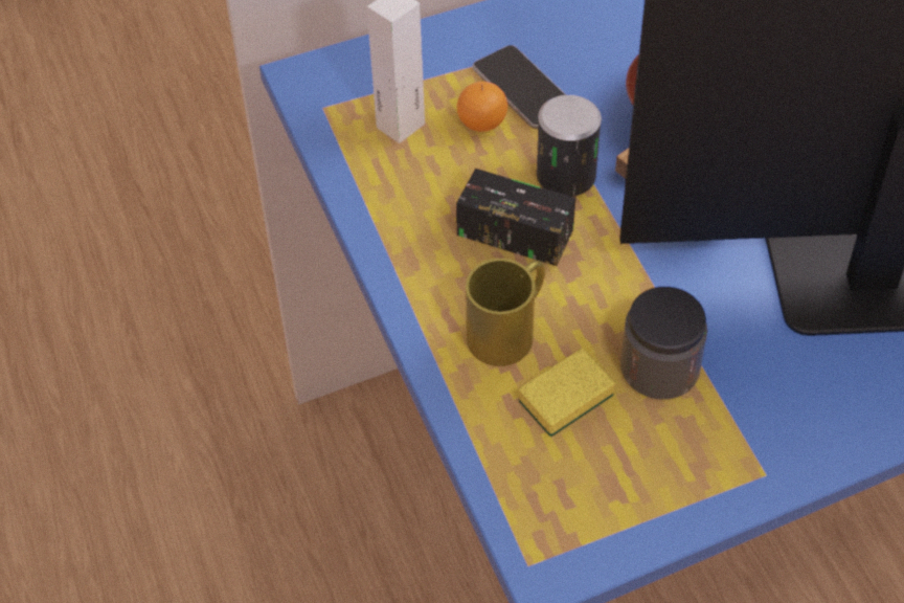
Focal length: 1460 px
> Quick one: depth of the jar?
About 1.52 meters
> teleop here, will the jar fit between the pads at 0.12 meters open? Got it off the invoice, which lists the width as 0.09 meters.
Yep
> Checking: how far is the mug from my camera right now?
About 1.72 meters
